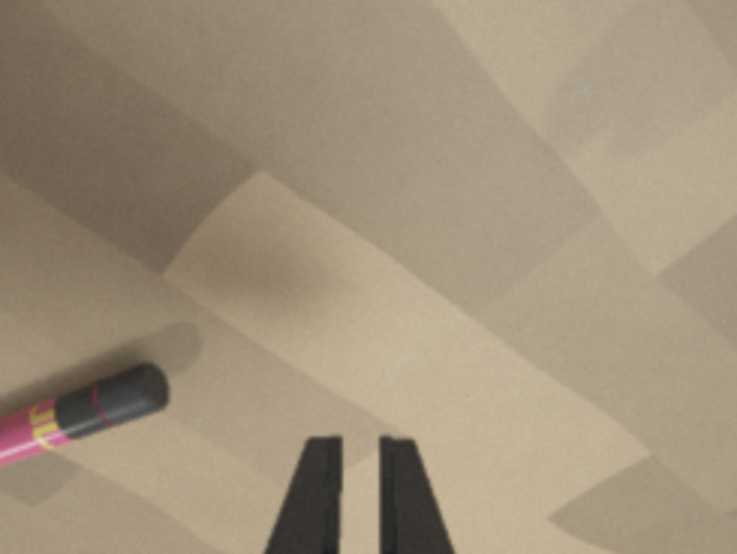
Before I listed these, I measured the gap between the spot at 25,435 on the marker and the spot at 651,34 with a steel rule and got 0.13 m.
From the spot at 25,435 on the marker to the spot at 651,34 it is 0.13 m.
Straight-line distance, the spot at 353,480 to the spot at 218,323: 0.049 m.
